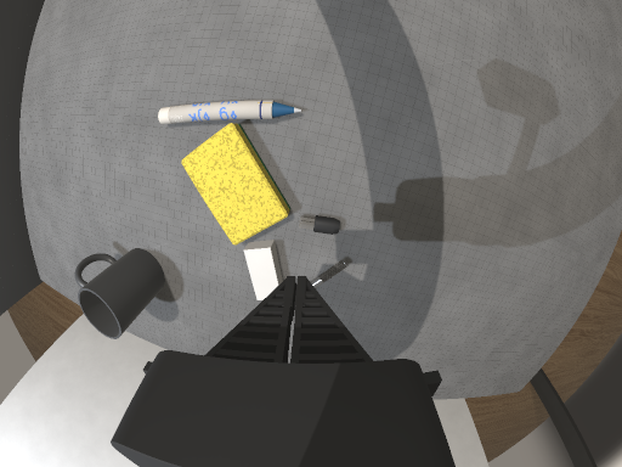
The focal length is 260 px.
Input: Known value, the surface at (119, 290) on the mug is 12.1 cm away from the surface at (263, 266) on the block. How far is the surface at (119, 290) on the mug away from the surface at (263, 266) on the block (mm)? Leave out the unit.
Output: 121
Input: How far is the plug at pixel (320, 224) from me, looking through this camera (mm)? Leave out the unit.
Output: 180
